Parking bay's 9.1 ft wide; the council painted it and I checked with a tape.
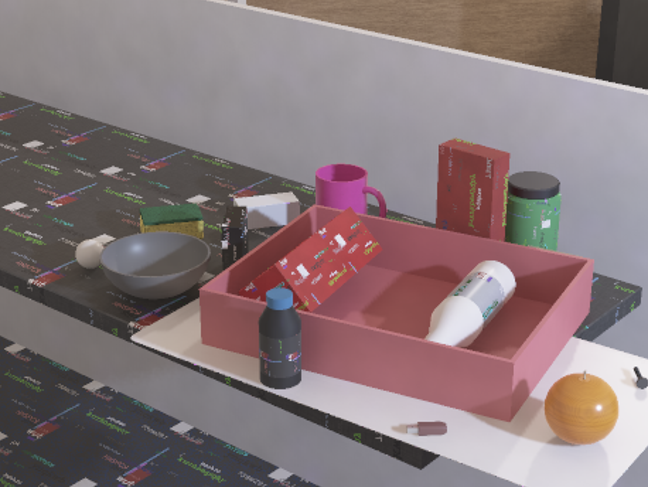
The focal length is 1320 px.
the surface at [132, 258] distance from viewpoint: 5.9 ft
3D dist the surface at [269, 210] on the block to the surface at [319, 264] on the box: 1 ft
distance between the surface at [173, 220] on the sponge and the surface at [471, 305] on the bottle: 1.7 ft
